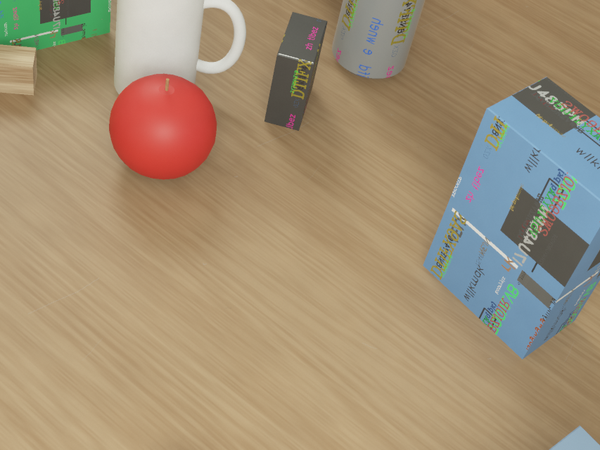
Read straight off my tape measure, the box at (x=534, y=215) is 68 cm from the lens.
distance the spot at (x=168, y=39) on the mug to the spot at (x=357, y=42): 18.4 cm
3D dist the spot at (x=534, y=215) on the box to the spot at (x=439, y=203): 17 cm
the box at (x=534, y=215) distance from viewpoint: 68 cm
